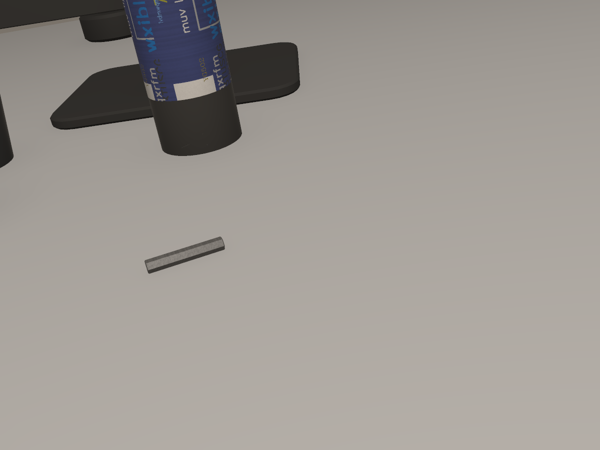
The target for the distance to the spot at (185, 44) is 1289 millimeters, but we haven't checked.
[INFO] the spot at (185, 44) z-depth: 413 millimeters.
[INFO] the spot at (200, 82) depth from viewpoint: 427 millimeters.
